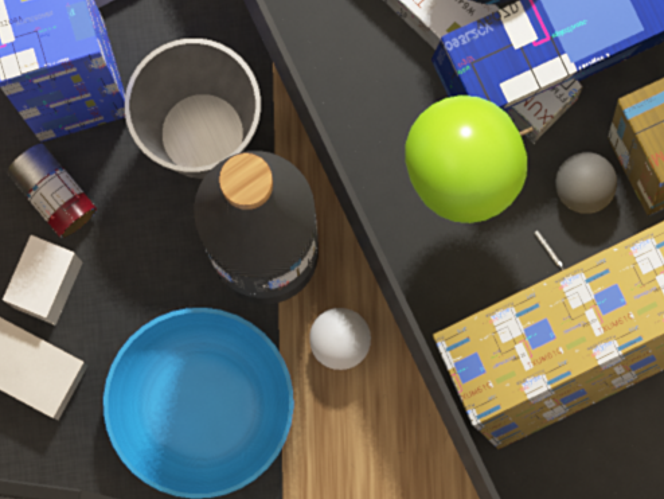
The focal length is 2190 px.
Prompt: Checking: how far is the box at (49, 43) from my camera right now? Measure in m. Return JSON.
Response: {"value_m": 1.38}

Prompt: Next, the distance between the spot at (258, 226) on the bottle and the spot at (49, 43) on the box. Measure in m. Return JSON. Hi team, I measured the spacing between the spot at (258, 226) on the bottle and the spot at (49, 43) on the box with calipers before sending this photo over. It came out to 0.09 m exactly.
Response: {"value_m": 0.09}

